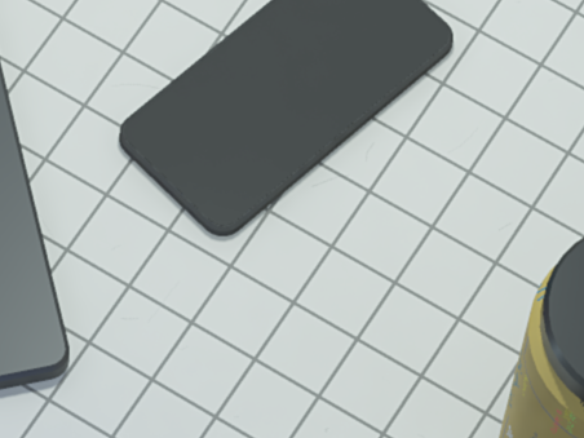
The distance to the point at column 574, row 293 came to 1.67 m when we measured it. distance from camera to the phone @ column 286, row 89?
Relative to the camera, the phone @ column 286, row 89 sits at a depth of 1.88 m.
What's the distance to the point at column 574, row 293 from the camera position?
The distance from the camera to the point at column 574, row 293 is 1.67 m.
